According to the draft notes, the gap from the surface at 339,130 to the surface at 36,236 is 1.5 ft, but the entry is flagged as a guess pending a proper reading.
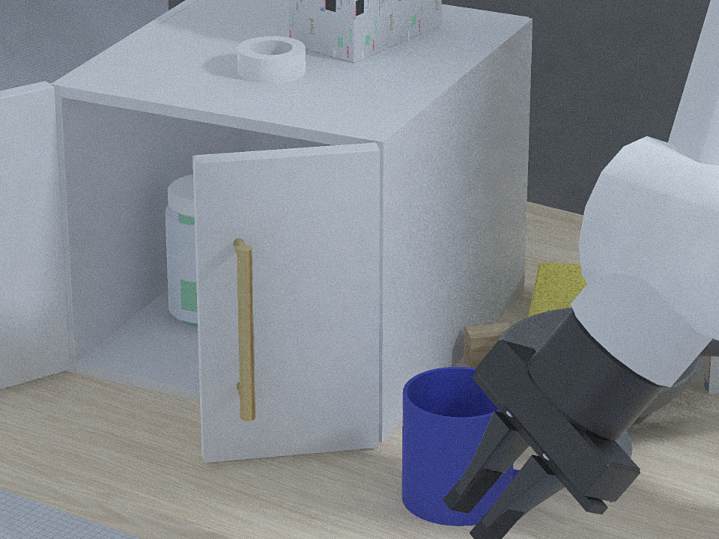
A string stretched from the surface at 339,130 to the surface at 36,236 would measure 0.9 ft.
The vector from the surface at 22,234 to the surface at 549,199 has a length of 2.5 ft.
